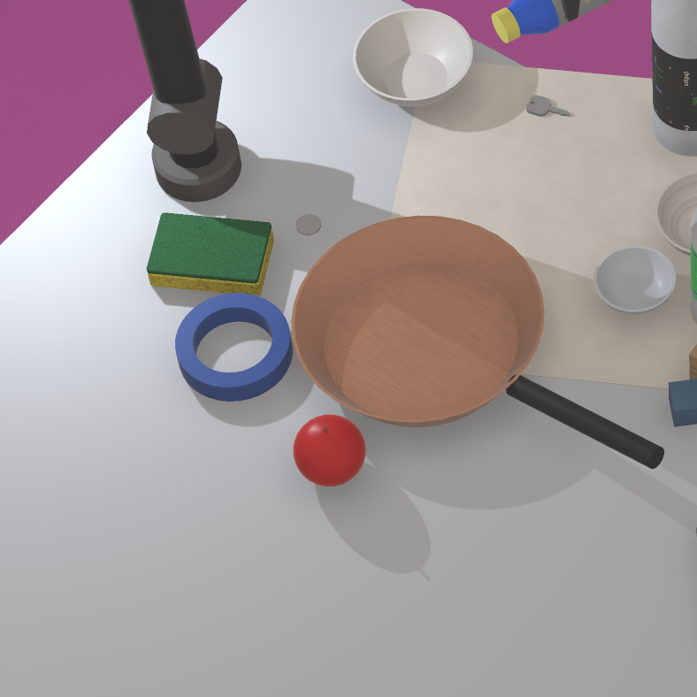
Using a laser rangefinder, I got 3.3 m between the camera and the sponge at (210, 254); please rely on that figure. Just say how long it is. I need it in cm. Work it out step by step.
Depth = 330.0 cm (from the question)
Endpoints: (151, 248), (269, 259)
Span in the image = √((269 − 151)² + (259 − 248)²) = 119 px
Focal length ≈ 3040 px
Physical span = depth × span in the image / focal length = 330.0 × 119 / 3040 = 12.9 cm
